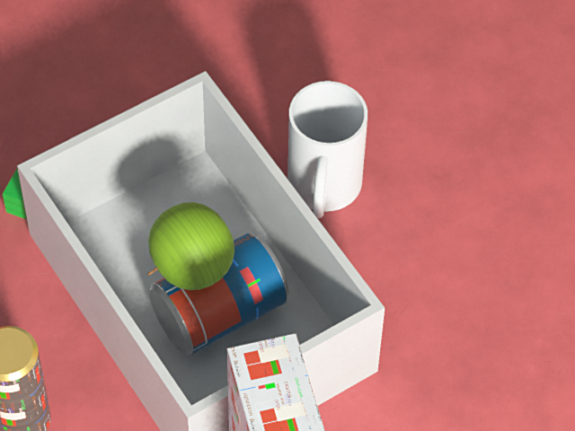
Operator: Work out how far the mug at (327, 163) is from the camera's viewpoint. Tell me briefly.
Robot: About 1.85 m from the camera.
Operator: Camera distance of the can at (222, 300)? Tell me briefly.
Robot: Roughly 1.8 m from the viewpoint.
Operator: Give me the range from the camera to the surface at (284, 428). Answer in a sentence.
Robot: It's roughly 1.56 m from the lens.
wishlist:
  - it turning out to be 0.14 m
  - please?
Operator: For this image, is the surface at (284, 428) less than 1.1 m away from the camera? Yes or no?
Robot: No
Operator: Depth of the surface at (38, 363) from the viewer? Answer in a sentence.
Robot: The camera is 1.71 m from the surface at (38, 363).
